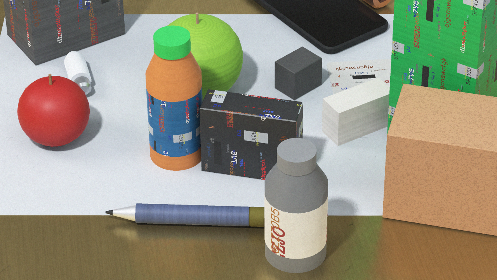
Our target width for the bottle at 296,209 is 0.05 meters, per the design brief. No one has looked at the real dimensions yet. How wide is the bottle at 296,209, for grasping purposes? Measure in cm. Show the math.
Depth ≈ 125.6 cm
Endpoints: (264, 205), (327, 205)
Span in the image = 327 − 264 = 63 px
Focal length ≈ 1640 px
Actual span = depth × span in the image / focal length = 125.6 × 63 / 1640 = 4.8 cm
